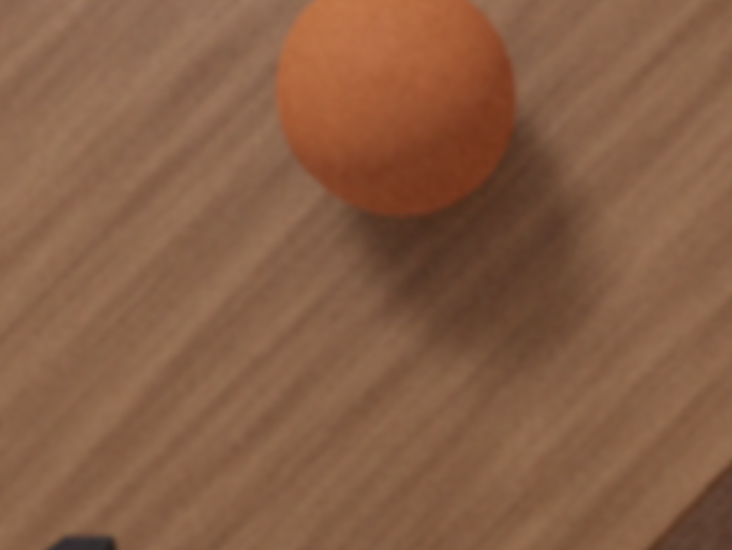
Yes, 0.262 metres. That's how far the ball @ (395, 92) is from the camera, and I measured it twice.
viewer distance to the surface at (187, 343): 0.32 metres
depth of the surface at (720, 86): 0.306 metres
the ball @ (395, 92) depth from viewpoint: 0.262 metres
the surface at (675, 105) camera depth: 0.307 metres
